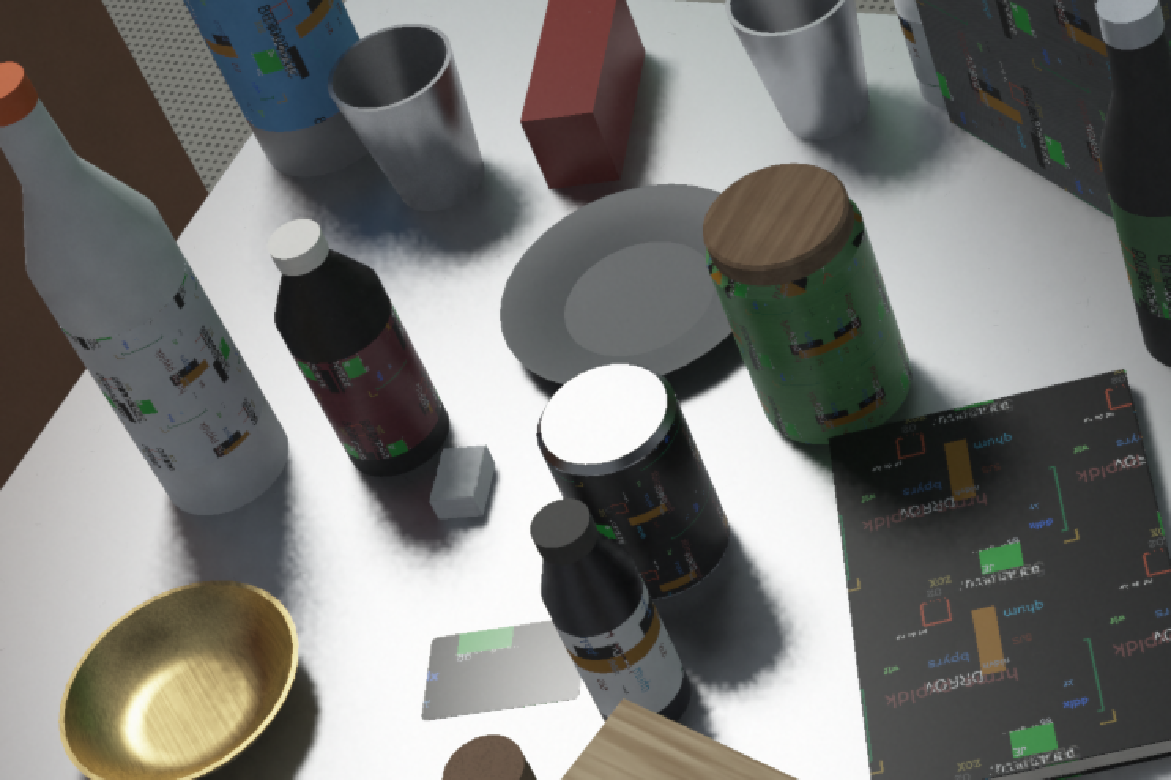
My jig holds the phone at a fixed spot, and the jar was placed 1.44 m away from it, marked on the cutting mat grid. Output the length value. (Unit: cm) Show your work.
Depth = 144.0 cm (your figure)
Endpoints: (759, 169), (851, 430)
Apparent size = √((851 − 759)² + (430 − 169)²) = 277 px
Focal length ≈ 2730 px
Real size = depth × apparent size / focal length = 144.0 × 277 / 2730 = 14.6 cm
